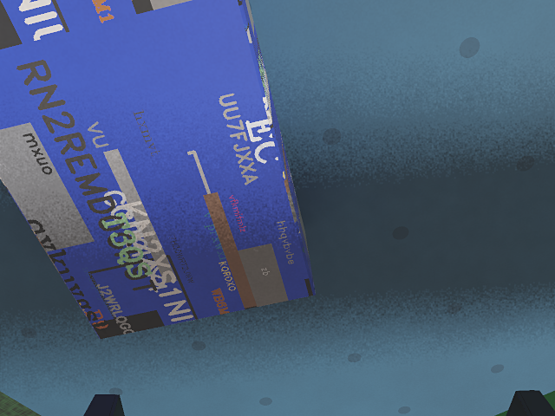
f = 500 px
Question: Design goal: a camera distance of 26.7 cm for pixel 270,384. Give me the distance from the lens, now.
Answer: about 23.7 cm

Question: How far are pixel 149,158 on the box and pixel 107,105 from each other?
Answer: about 1.7 cm

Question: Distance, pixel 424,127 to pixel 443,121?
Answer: about 0.7 cm

